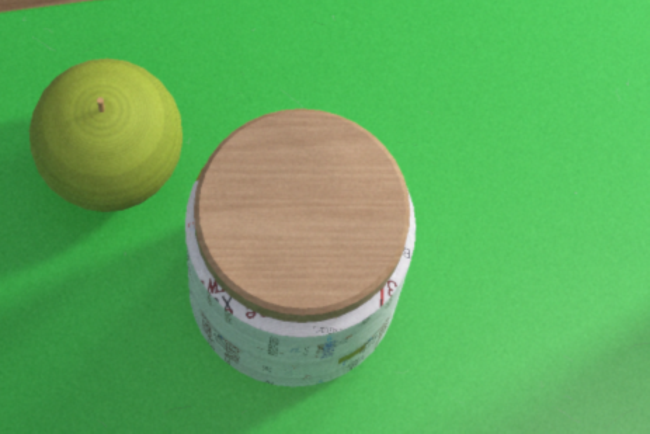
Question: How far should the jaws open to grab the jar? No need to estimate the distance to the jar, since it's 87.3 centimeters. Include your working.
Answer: Distance from the camera ≈ 87.3 cm (from the question)
Edge pixels: (187, 247), (413, 247)
Apparent size = 413 − 187 = 226 px
Focal length ≈ 1870 px
True size = distance from the camera × apparent size / focal length = 87.3 × 226 / 1870 = 10.6 cm
